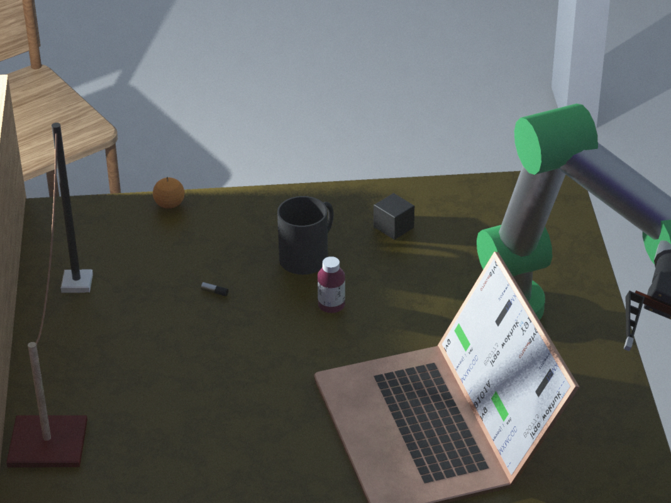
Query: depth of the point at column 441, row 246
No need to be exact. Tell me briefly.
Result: 3.3 metres or so.
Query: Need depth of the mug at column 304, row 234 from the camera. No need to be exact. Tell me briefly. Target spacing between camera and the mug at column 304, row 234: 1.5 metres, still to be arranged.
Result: About 3.2 metres.
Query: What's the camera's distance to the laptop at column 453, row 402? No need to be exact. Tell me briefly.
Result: Approximately 2.9 metres.
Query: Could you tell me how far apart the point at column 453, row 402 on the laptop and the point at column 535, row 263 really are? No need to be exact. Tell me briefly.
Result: roughly 0.3 metres
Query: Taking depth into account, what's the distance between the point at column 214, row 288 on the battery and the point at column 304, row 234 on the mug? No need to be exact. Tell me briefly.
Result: Close to 0.2 metres.
